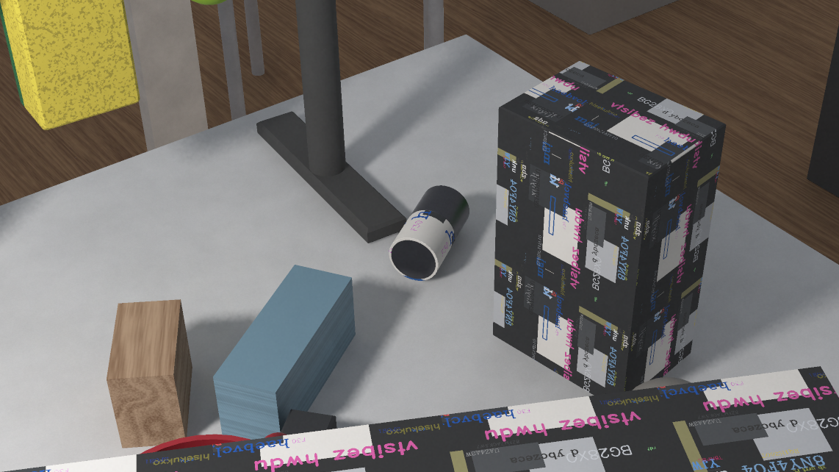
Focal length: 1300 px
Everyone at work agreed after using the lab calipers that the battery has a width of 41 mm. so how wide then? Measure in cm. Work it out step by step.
True span ≈ 4.1 cm (from the question)
No estimate is needed, so the answer is 4.1 cm.
